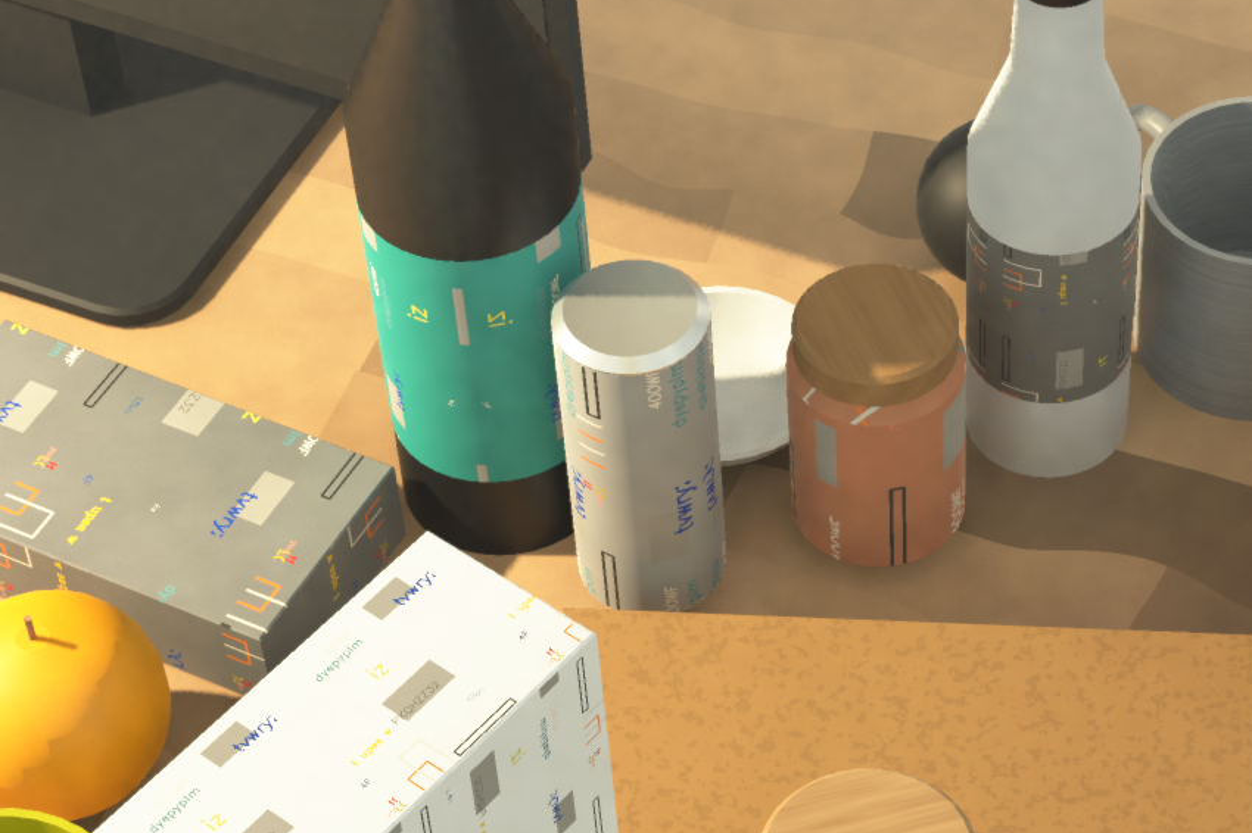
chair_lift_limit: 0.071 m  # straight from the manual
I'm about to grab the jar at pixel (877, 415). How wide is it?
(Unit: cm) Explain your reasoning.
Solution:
Distance ≈ 133.4 cm
Opposite edges: (788, 415), (965, 415)
Size in the image = 965 - 788 = 177 px
Focal length ≈ 3850 px
Real size = distance × size in the image / focal length = 133.4 × 177 / 3850 = 6.1 cm
